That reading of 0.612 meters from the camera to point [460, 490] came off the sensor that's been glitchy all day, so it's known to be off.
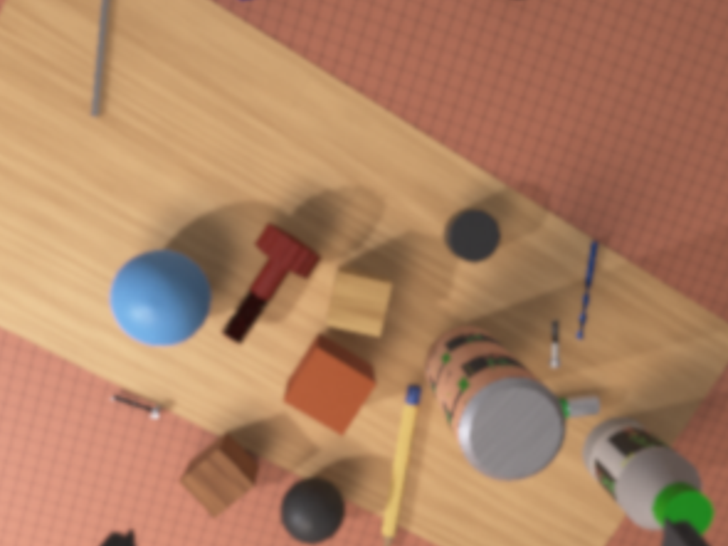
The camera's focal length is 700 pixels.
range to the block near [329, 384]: 0.41 meters
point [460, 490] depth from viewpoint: 0.47 meters
